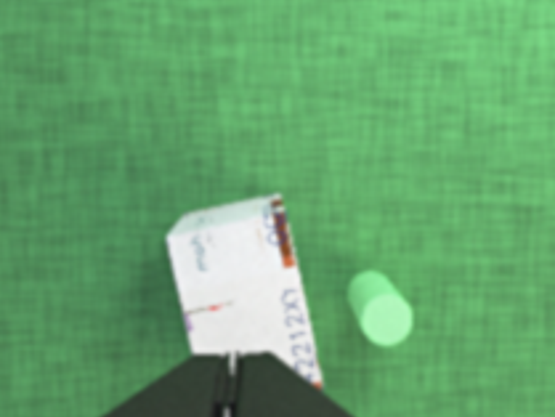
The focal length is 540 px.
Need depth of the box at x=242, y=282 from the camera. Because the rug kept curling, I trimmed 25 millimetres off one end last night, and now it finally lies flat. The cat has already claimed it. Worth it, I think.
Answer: About 391 millimetres.
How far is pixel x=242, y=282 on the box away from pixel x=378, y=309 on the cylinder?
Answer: About 112 millimetres.
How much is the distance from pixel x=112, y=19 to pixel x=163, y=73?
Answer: About 62 millimetres.
